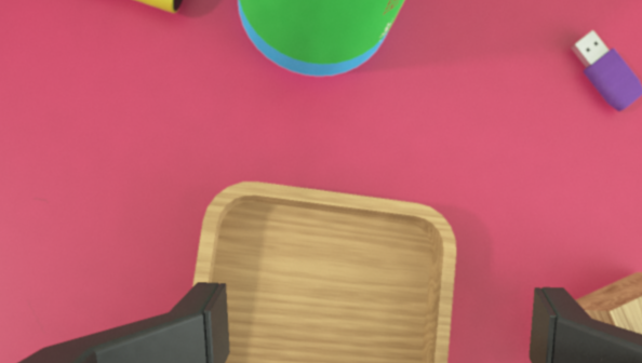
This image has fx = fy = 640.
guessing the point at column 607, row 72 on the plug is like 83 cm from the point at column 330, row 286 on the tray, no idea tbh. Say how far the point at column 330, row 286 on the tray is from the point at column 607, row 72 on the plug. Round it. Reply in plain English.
I get 16 cm.
